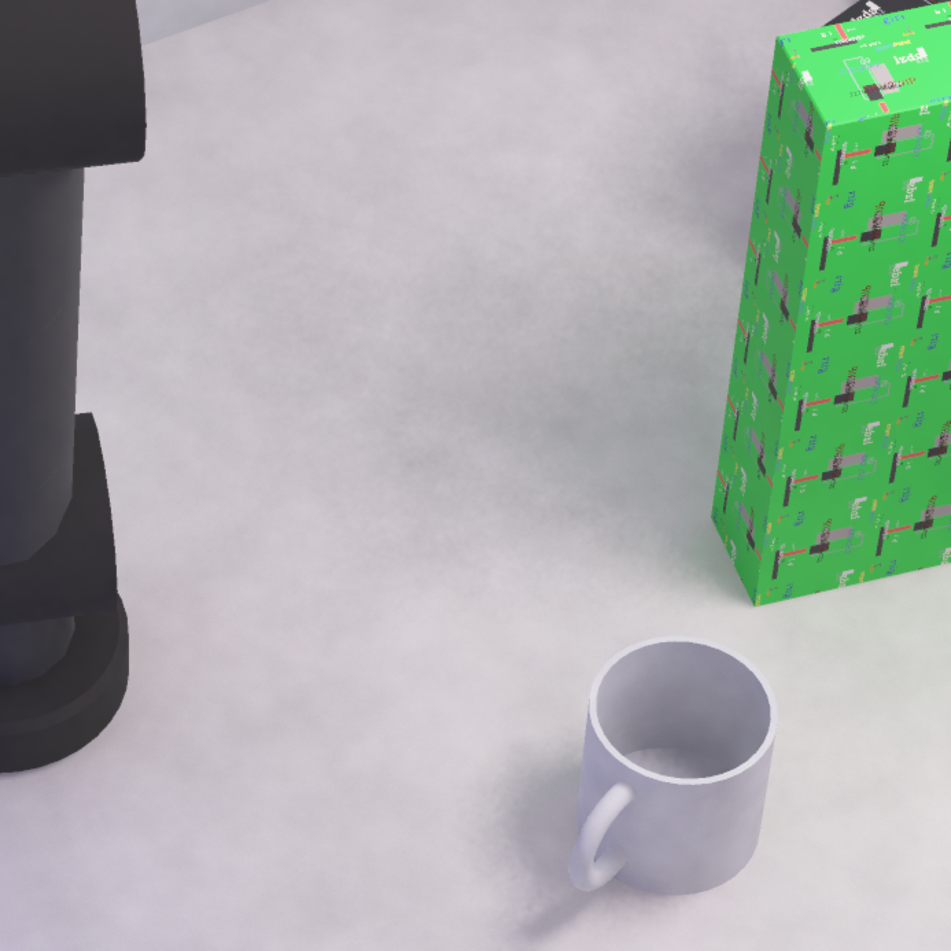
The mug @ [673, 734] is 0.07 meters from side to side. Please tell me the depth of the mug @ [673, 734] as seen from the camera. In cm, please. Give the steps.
True size ≈ 7.0 cm (as stated)
Opposite edges: (583, 757), (767, 779)
Apparent size = √((767 - 583)² + (779 - 757)²) = 185 px
Focal length ≈ 4400 px
Depth = focal length × true size / apparent size = 4400 × 7.0 / 185 = 166.5 cm
